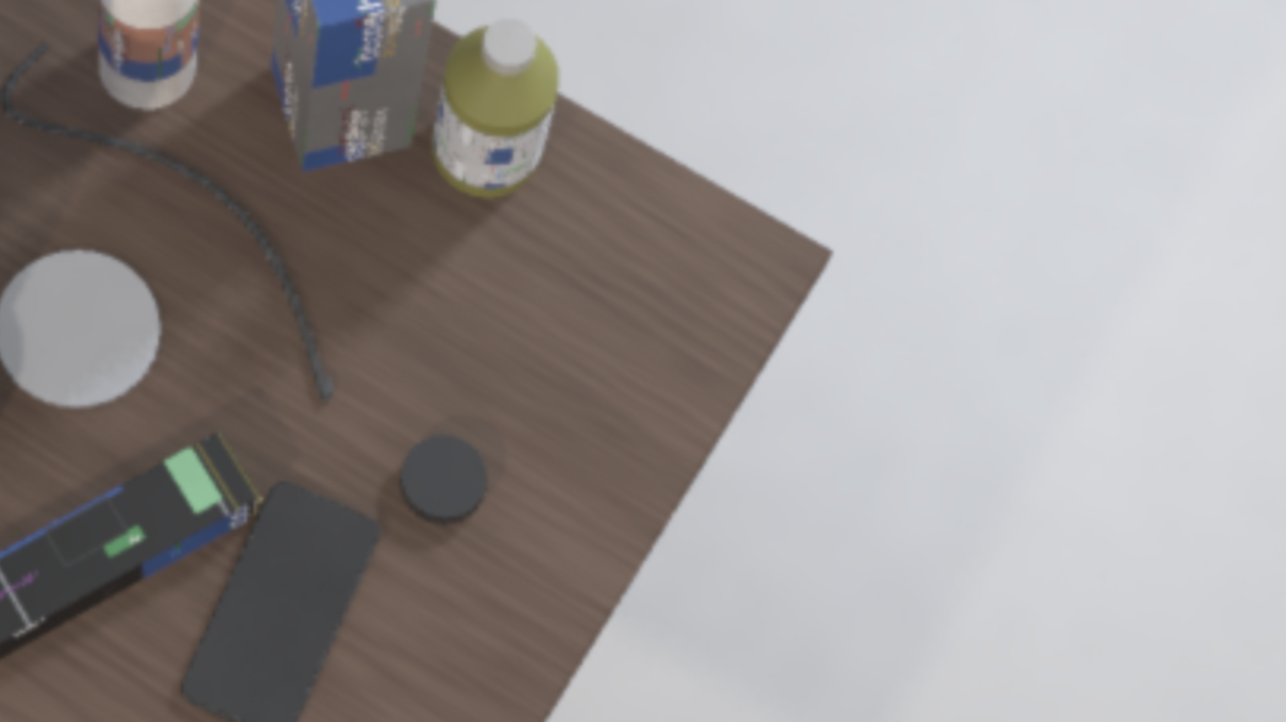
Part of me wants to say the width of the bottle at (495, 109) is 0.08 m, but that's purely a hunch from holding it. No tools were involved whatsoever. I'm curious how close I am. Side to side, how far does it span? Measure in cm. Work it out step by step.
Distance from the camera ≈ 214.6 cm
Edge pixels: (440, 96), (549, 118)
Apparent size = √((549 - 440)² + (118 - 96)²) = 111 px
Focal length ≈ 3680 px
True size = distance from the camera × apparent size / focal length = 214.6 × 111 / 3680 = 6.5 cm
